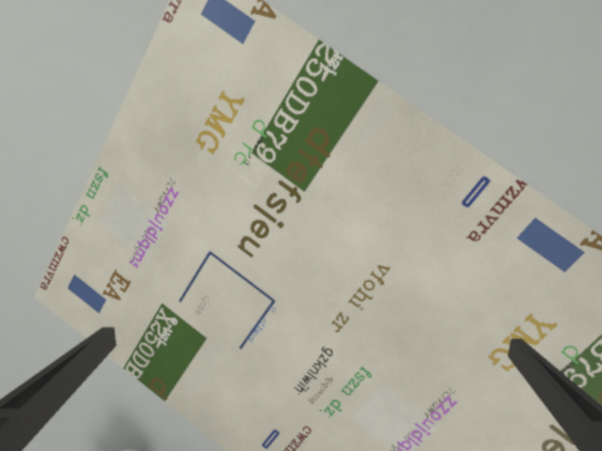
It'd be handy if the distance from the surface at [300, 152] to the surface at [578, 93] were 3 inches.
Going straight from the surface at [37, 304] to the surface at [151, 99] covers 6 inches.
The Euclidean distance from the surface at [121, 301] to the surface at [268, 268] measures 4 inches.
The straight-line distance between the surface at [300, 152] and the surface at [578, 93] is 4 inches.
